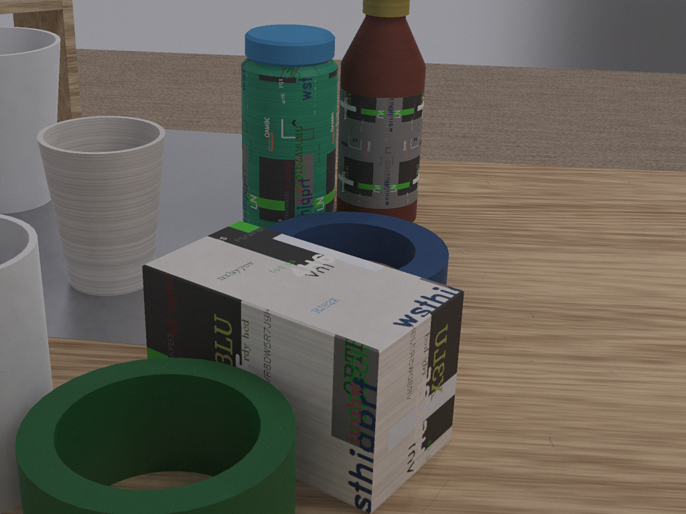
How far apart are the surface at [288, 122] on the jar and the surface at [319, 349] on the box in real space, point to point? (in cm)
~24.8 cm.
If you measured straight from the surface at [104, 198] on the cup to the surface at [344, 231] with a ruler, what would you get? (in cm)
~15.4 cm.
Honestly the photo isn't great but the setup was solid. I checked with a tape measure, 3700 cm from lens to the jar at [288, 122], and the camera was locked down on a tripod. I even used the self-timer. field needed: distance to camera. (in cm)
Roughly 61.3 cm. The 3700 cm figure must have the wrong number or unit.
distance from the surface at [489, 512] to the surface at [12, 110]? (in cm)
~41.4 cm.
